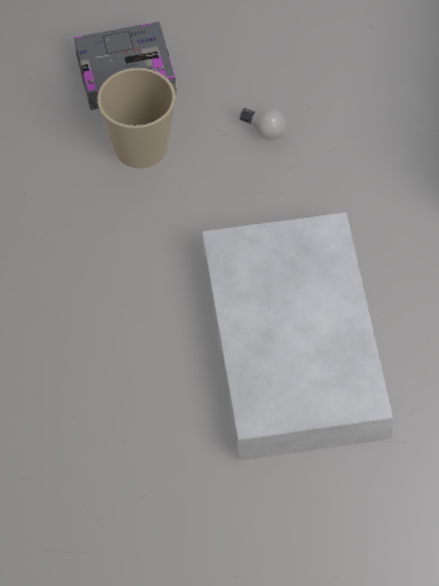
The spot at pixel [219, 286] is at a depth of 1.85 m.
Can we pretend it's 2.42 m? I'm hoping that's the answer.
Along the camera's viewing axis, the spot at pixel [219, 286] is 1.85 m out.
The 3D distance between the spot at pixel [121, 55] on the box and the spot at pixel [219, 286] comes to 0.31 m.
